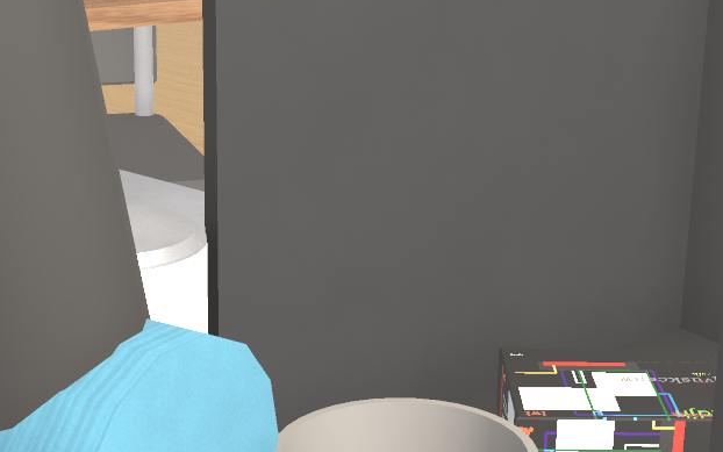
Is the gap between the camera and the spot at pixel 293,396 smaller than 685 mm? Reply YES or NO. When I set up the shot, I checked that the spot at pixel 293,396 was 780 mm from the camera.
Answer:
NO
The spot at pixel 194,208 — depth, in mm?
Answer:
1250 mm
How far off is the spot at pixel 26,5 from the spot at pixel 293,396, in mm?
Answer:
423 mm
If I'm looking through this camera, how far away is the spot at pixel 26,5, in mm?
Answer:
386 mm
